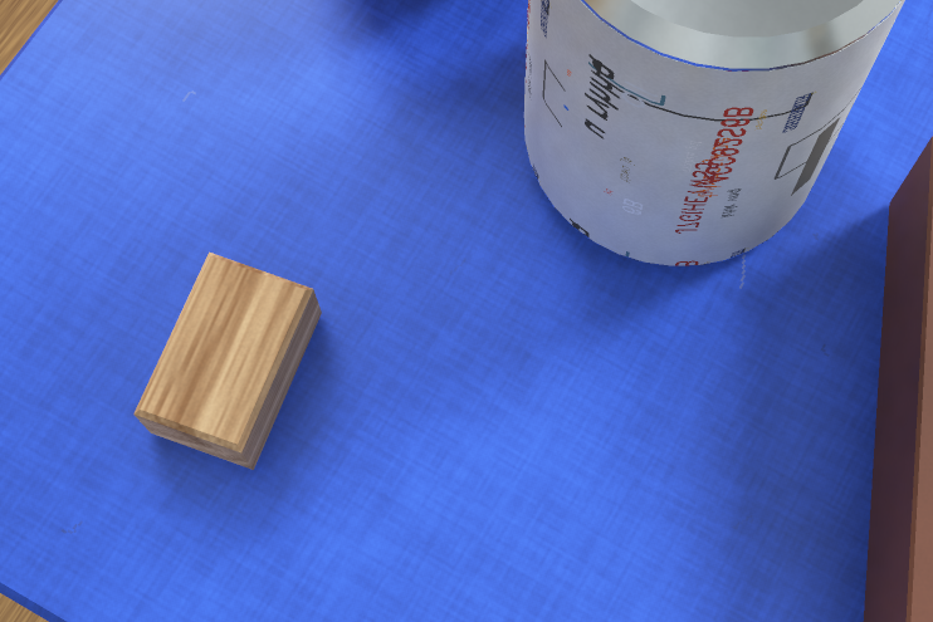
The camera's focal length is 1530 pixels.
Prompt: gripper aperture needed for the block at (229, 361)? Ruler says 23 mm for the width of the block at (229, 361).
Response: 23 mm

